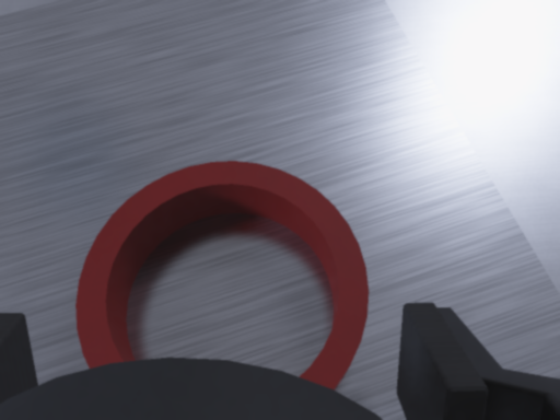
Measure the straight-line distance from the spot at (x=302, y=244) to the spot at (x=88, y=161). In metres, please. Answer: 0.098m
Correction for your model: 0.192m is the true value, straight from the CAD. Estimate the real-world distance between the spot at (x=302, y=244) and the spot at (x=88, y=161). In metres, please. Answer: 0.192m
